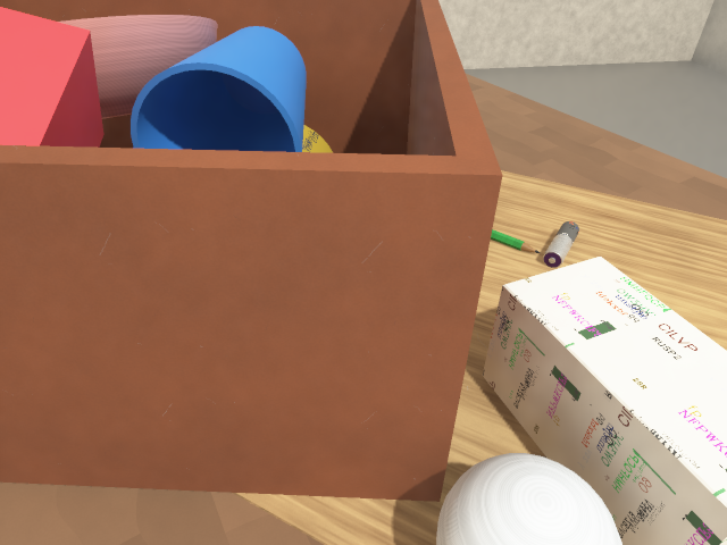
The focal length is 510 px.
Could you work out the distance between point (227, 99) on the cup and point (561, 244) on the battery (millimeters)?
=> Approximately 260 mm.
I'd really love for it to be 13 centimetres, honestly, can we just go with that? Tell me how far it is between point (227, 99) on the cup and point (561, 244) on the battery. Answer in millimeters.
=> Approximately 260 mm.
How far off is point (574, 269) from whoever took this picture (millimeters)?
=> Approximately 266 mm.
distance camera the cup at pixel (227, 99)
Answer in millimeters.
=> Approximately 337 mm.
